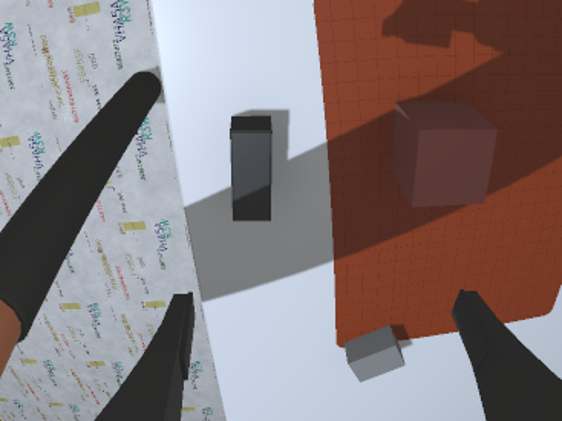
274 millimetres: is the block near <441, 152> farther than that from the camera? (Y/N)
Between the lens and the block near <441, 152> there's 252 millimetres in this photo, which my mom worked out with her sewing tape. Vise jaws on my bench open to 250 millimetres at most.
N
